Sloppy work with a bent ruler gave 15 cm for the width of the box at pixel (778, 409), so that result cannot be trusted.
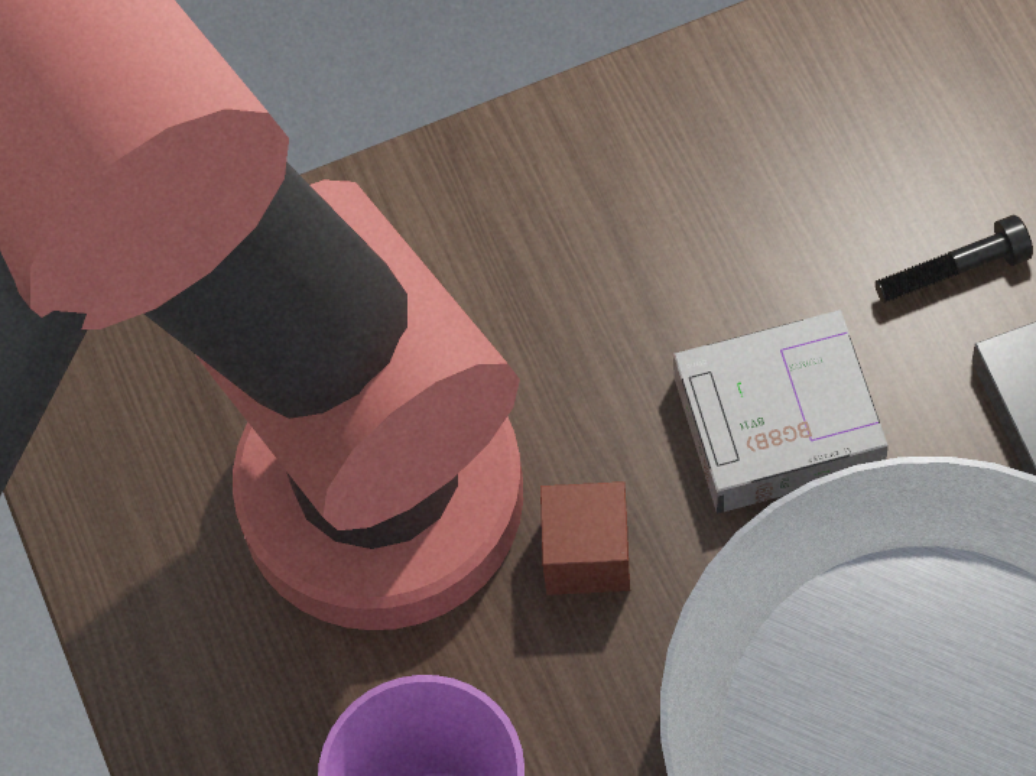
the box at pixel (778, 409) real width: 8 cm
